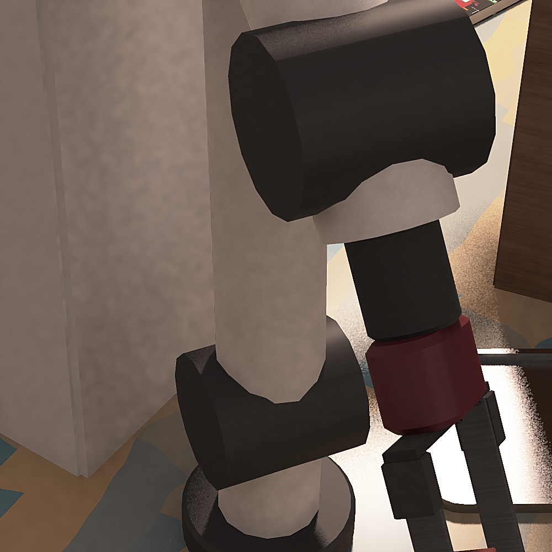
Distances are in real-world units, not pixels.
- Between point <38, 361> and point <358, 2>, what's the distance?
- 53.2 cm.
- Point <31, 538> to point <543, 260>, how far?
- 53.4 cm.
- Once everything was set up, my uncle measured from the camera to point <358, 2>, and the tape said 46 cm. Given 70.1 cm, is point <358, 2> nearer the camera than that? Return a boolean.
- True
